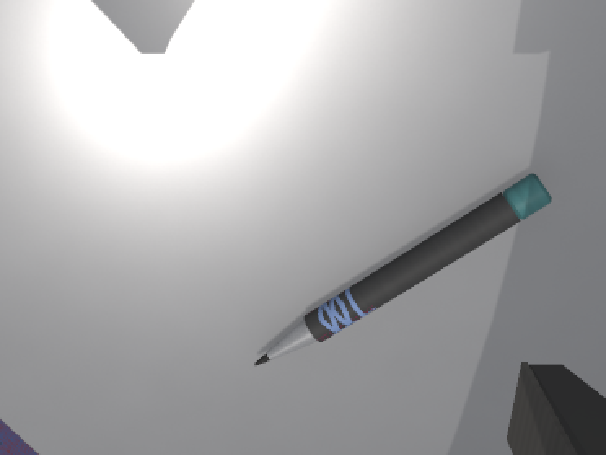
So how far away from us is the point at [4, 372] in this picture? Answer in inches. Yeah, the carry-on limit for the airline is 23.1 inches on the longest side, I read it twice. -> 11 inches
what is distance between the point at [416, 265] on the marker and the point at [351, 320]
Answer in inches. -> 1.2 inches
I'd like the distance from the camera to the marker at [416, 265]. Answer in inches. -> 10 inches
